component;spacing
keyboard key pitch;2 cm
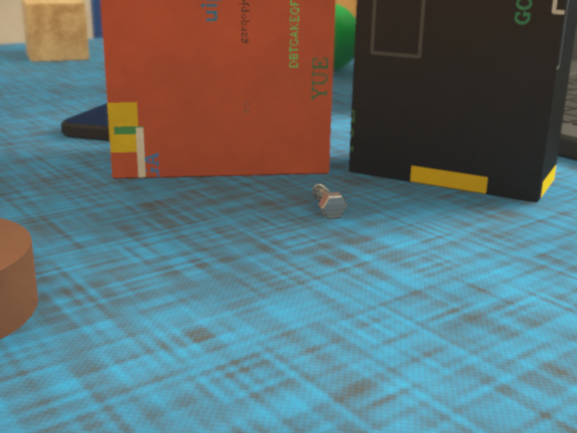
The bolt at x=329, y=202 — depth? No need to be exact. around 29 cm
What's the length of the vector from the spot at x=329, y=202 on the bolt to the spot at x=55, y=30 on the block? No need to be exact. around 46 cm
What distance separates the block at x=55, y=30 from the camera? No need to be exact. around 66 cm
